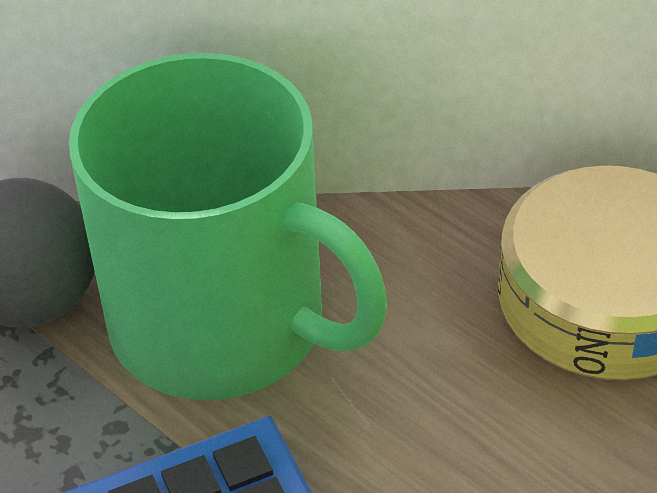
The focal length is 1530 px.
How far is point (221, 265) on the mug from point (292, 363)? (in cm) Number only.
7

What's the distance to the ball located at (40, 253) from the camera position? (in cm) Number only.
56

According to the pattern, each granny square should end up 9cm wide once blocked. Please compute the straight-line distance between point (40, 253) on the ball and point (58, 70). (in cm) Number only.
8

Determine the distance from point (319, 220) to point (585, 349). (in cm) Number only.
11

